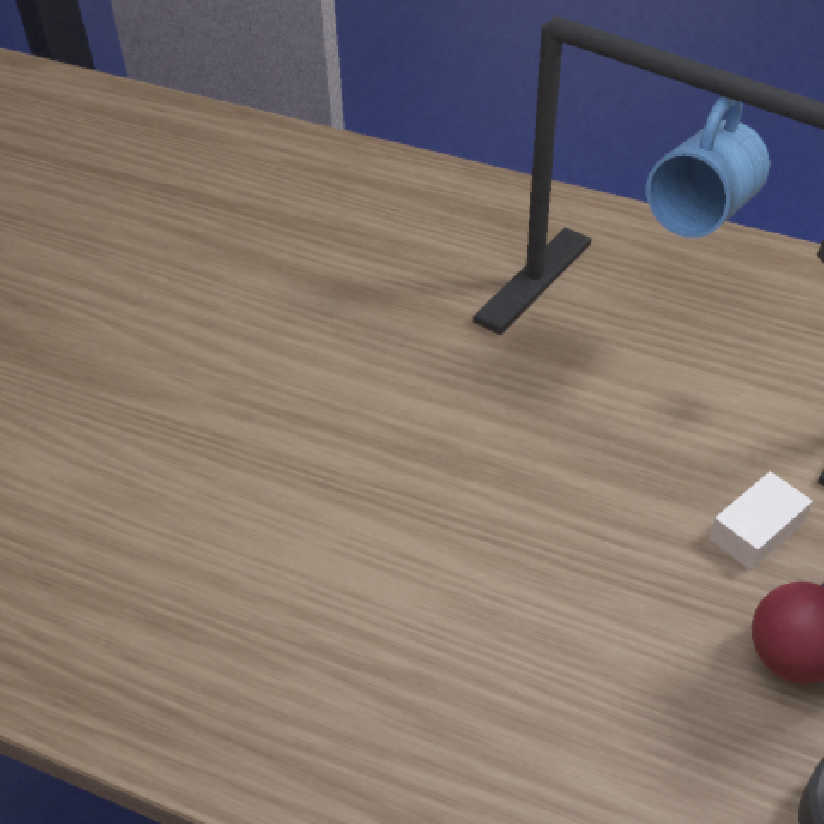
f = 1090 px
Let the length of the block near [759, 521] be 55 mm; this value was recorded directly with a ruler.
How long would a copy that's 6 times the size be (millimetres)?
330mm
